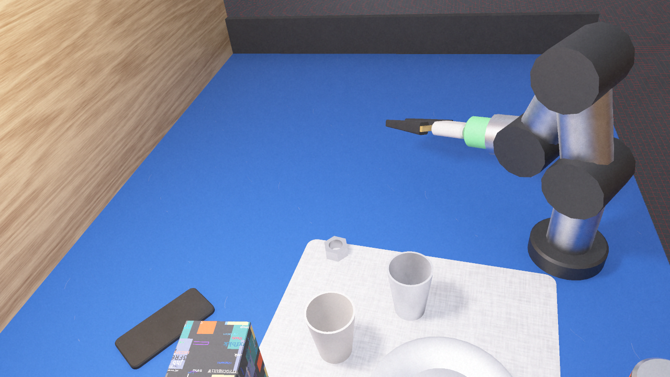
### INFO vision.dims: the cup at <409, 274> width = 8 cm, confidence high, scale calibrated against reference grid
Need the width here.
8 cm

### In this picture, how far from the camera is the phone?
106.5 cm

